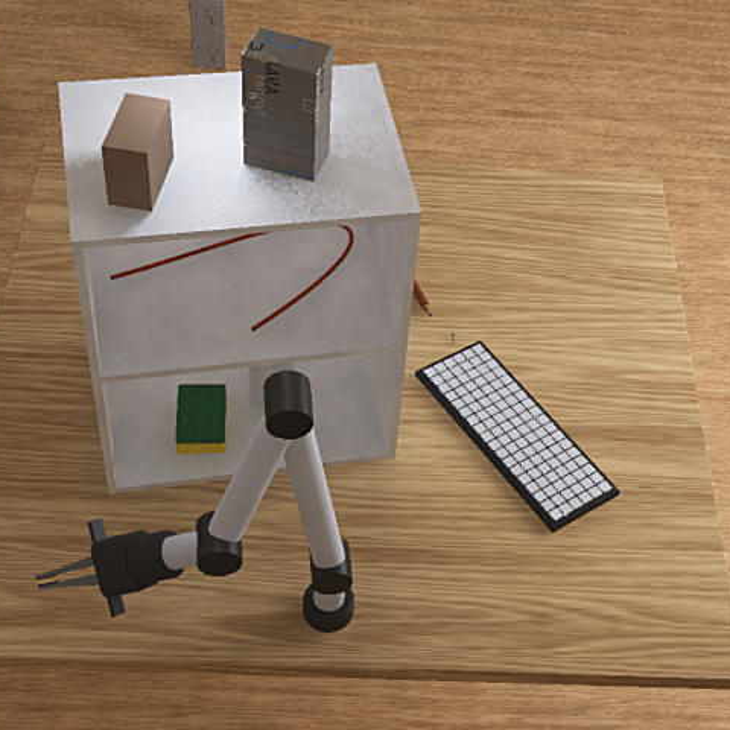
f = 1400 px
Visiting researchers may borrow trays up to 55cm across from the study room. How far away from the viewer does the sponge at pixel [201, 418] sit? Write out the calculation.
Real span ≈ 7.2 cm
Edges: (177, 418), (225, 418)
Span in pixels = 225 - 177 = 48 px
Distance from the camera = focal length × real span / span in pixels = 1400 × 7.2 / 48 = 210.0 cm
